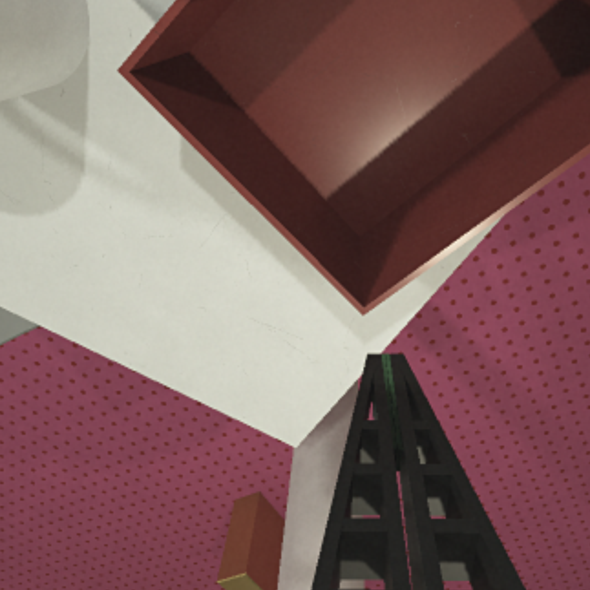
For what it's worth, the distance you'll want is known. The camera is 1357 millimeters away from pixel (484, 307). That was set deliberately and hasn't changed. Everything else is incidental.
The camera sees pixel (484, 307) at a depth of 1357 millimeters.
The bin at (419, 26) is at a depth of 242 millimeters.
